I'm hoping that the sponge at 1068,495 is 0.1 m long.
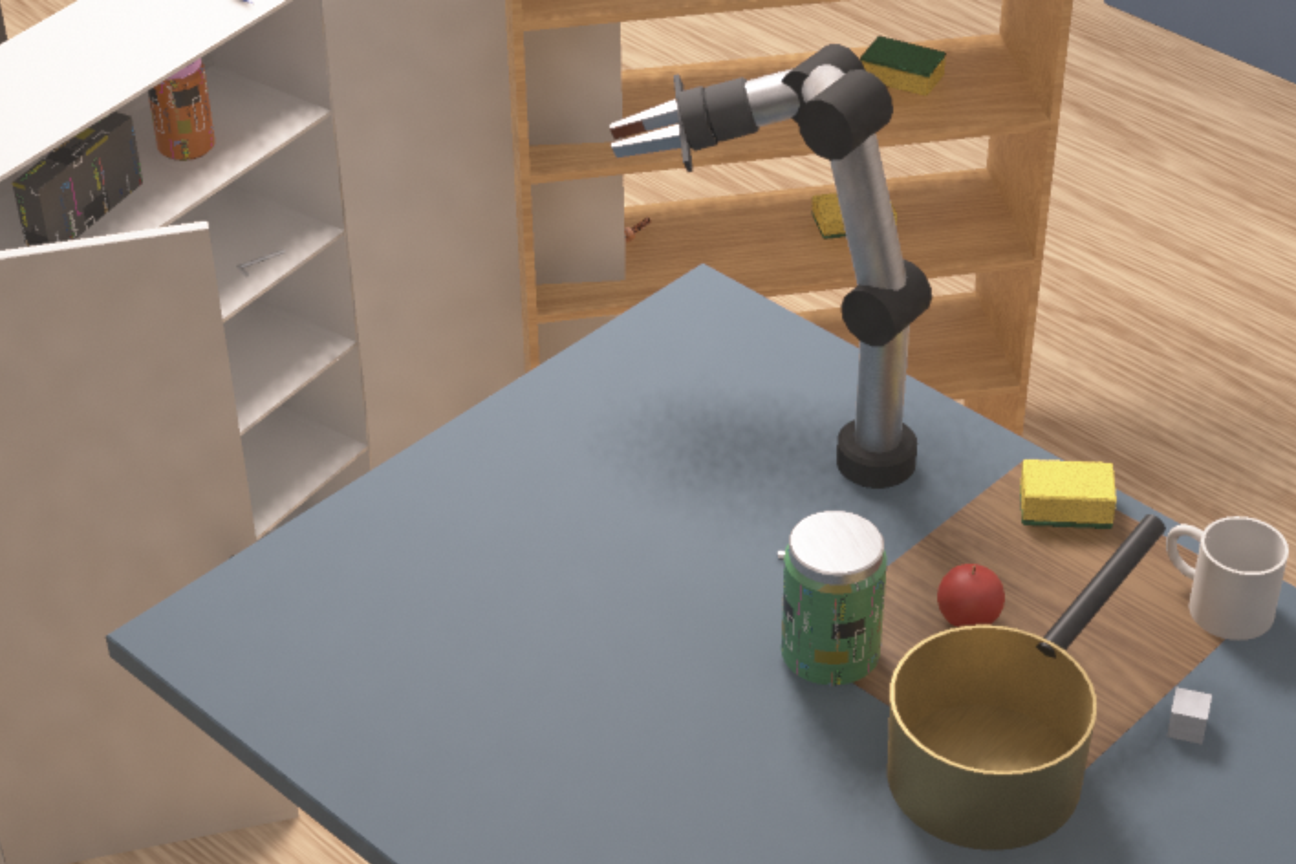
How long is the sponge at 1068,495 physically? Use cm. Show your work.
Distance ≈ 225.8 cm
Endpoints: (1020, 492), (1115, 496)
Size in pixels = √((1115 - 1020)² + (496 - 492)²) = 95 px
Focal length ≈ 2400 px
True size = distance · size in pixels / focal length = 225.8 · 95 / 2400 = 8.9 cm
